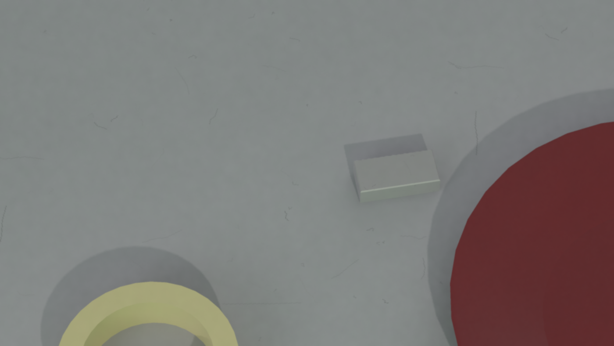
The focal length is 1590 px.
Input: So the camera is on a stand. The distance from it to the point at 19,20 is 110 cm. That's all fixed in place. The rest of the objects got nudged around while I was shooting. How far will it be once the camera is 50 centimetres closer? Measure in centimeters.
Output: 60 centimetres
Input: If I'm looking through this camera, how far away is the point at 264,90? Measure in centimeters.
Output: ~106.3 centimetres
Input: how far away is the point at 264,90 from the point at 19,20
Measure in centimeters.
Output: ~18.1 centimetres
